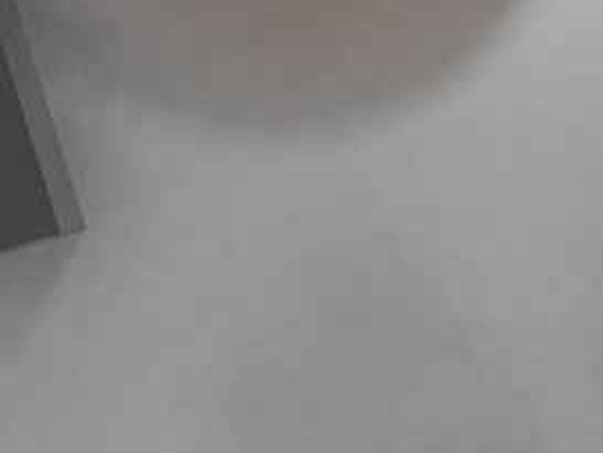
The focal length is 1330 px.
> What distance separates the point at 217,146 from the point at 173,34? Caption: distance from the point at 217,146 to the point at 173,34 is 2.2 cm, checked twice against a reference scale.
2.2 cm
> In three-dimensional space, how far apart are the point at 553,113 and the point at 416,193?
It comes to 3 cm.
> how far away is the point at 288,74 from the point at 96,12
It comes to 3.7 cm.
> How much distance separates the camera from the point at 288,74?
It's 24.5 cm away.
